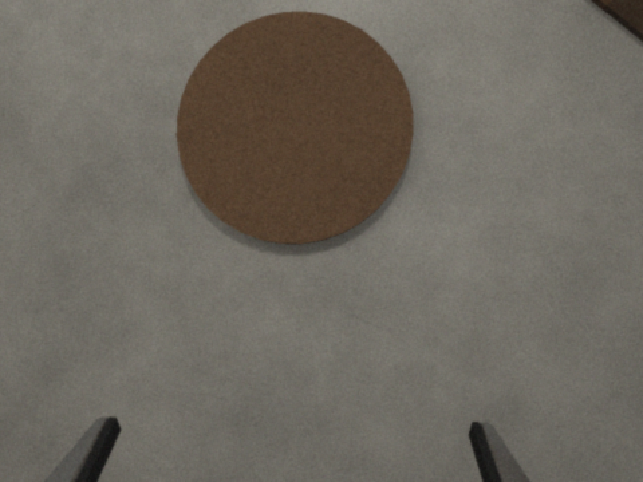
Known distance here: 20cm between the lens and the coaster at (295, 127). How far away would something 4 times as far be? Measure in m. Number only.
0.8
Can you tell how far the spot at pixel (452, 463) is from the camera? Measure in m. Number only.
0.189
